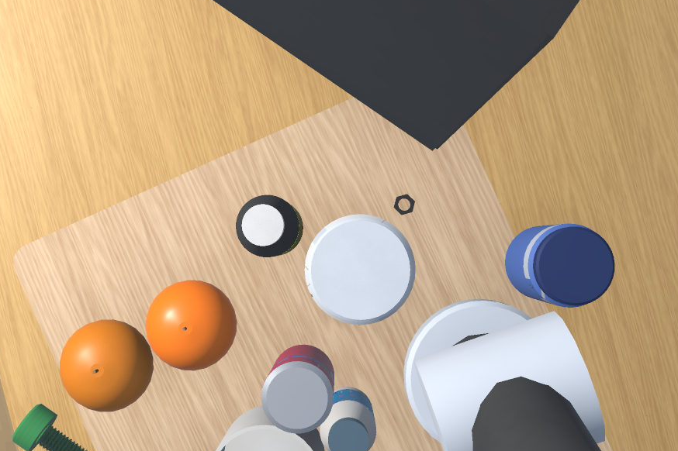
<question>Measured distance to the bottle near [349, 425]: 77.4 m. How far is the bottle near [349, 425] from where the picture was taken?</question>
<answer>77.4 m can't be right. It looks like about 77.4 centimeters.</answer>
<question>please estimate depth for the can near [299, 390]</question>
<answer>about 77 centimeters</answer>
